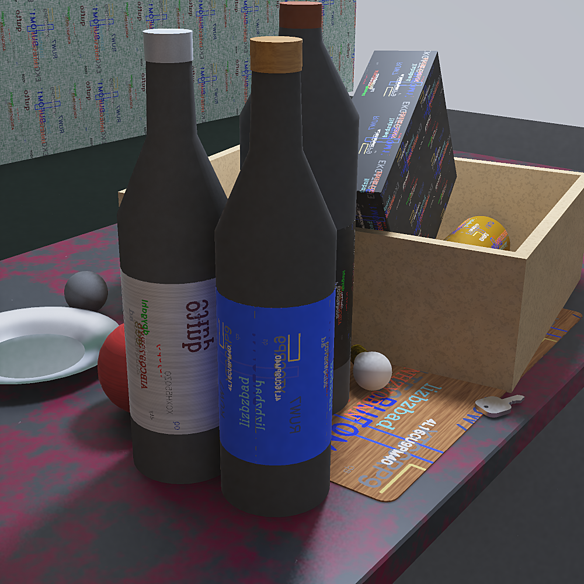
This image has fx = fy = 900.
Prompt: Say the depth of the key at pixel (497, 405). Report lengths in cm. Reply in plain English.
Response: Looks like 72.6 centimeters.

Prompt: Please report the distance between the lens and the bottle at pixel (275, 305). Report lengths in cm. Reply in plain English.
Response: I'd estimate 53.5 centimeters.

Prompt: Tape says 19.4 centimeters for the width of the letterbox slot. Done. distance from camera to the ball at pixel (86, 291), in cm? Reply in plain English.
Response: 87.7 centimeters from the camera.

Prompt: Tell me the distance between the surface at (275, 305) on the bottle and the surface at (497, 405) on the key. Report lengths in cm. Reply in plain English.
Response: Straight line: 27.2 centimeters.

